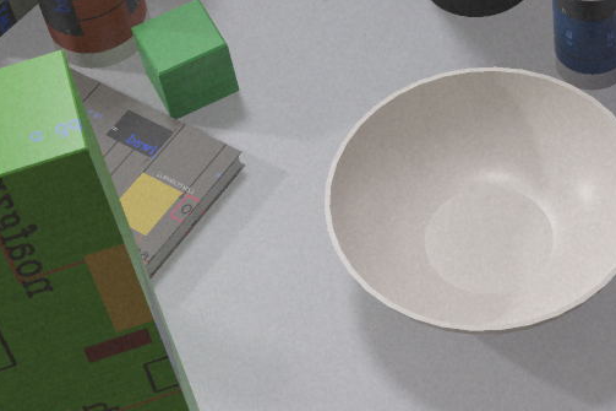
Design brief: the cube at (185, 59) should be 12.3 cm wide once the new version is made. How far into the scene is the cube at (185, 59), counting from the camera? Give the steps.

Physical size ≈ 5.2 cm
Endpoints: (148, 75), (224, 41)
Apparent size = √((224 - 148)² + (75 - 41)²) = 83 px
Focal length ≈ 1640 px
Distance = focal length · physical size / apparent size = 1640 · 5.2 / 83 = 102.7 cm
